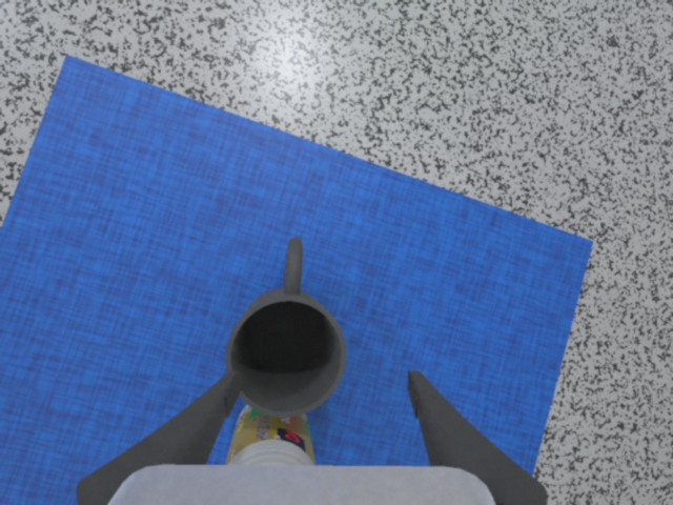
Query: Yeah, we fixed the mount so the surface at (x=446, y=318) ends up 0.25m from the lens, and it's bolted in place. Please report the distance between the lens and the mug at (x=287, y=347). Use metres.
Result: Approximately 0.23m
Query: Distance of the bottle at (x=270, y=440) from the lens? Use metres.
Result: Approximately 0.17m
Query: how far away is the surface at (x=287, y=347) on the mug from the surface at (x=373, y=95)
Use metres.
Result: Approximately 0.17m
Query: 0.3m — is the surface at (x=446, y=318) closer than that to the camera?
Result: Yes
